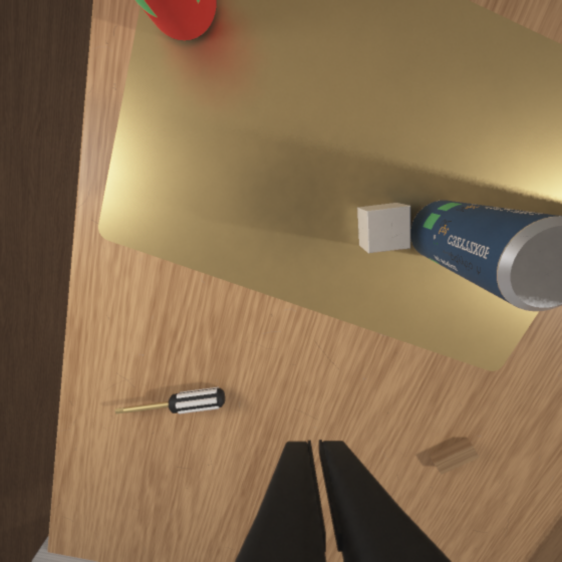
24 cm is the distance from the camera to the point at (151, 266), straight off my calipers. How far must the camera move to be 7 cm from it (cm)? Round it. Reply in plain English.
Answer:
Going by the figure you gave, it's 17 cm.
